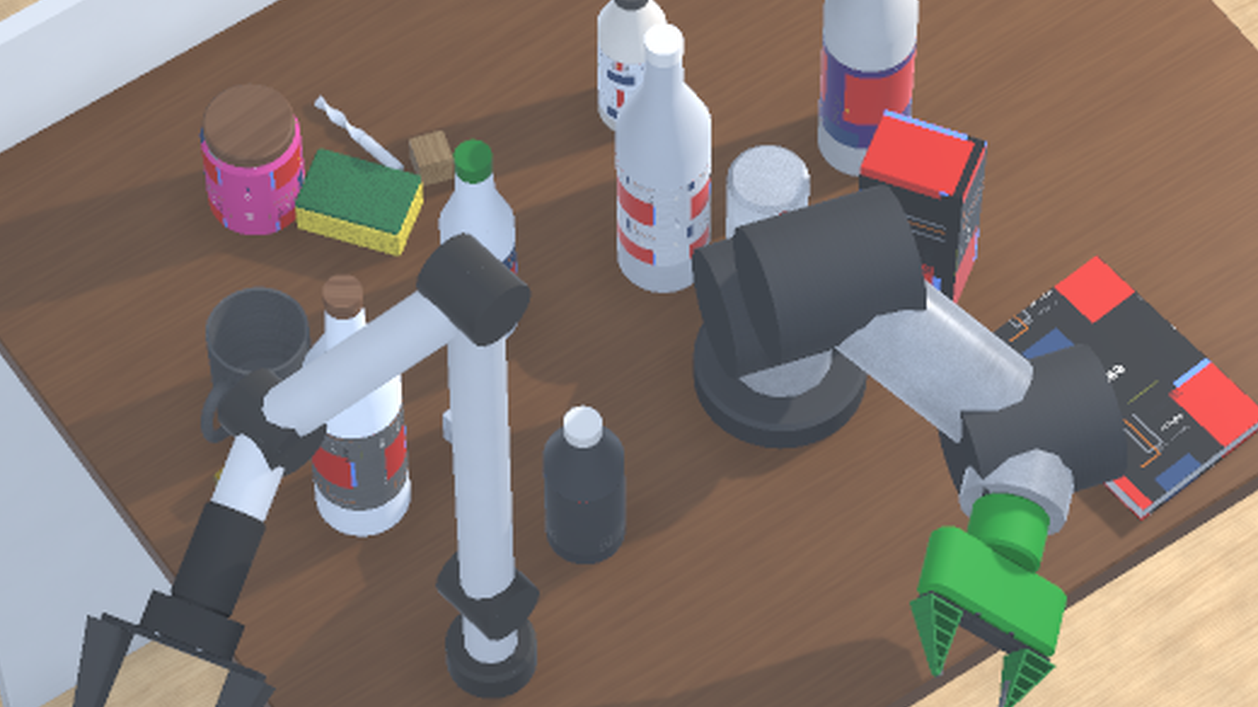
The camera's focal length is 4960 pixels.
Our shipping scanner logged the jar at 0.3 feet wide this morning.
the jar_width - 0.3 feet.
